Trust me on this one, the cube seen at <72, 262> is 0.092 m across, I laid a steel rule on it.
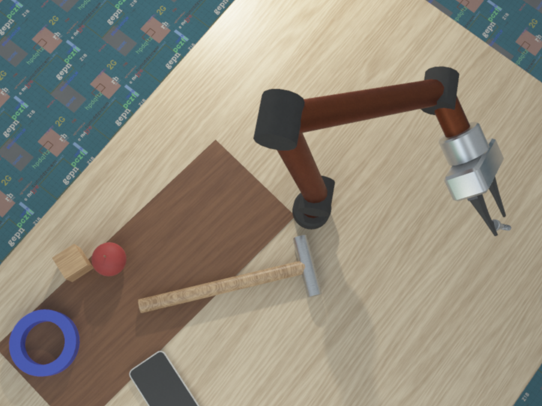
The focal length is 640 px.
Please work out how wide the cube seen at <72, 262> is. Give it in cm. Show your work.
Real size ~ 9.2 cm (your figure)
Answer: 9.2 cm
